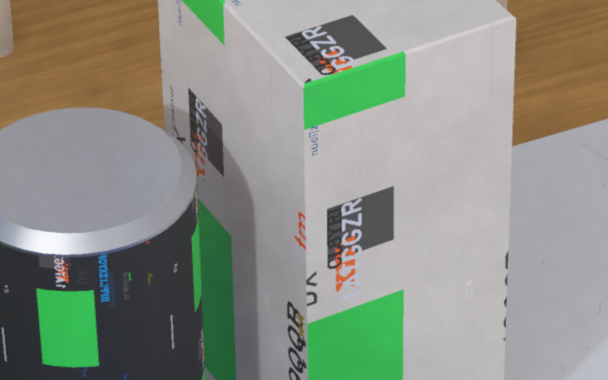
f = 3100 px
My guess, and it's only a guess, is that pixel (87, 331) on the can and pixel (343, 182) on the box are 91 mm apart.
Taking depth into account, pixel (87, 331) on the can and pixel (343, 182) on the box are 81 mm apart.
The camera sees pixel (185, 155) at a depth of 861 mm.
